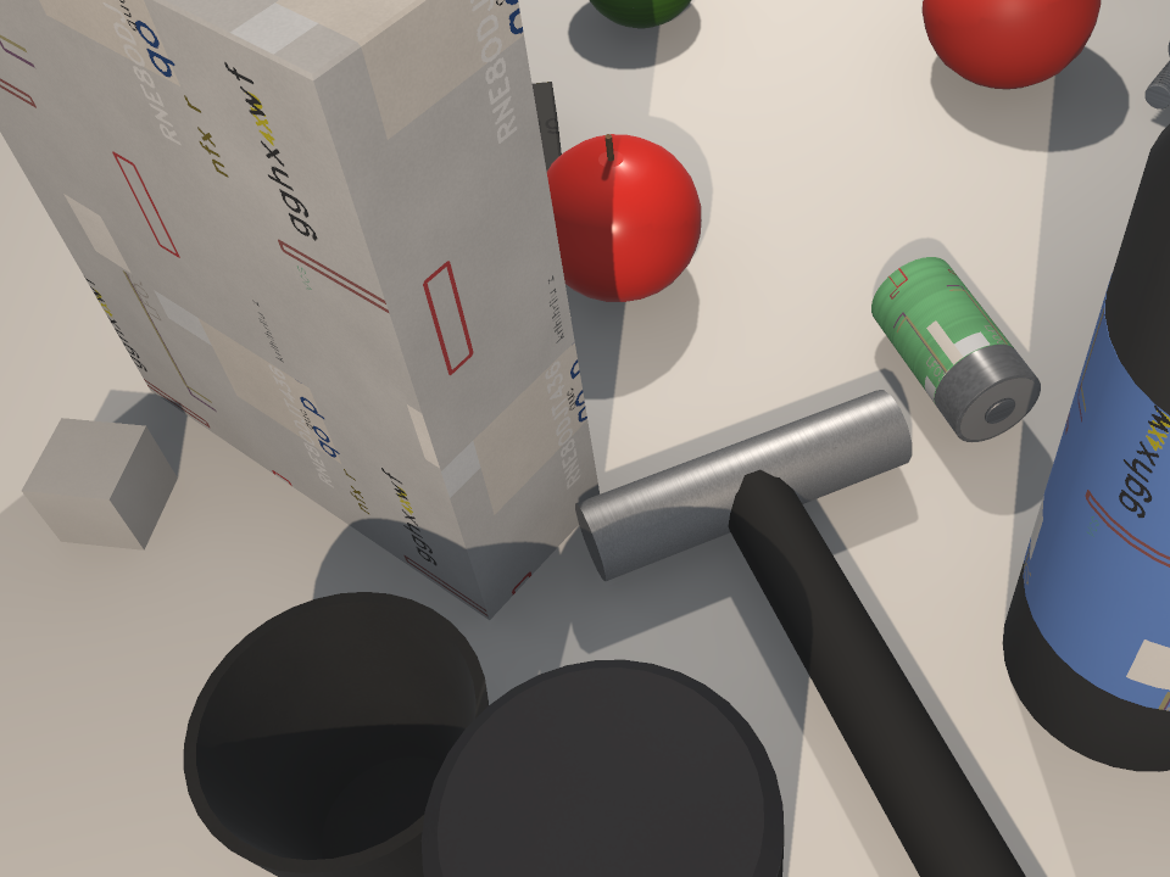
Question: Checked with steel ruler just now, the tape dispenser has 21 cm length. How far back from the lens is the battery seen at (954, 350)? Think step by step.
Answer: Actual size ≈ 6.8 cm
Endpoints: (893, 273), (1012, 426)
Size in pixels = √((1012 - 893)² + (426 - 273)²) = 194 px
Focal length ≈ 1300 px
Depth = focal length × actual size / size in pixels = 1300 × 6.8 / 194 = 45.6 cm
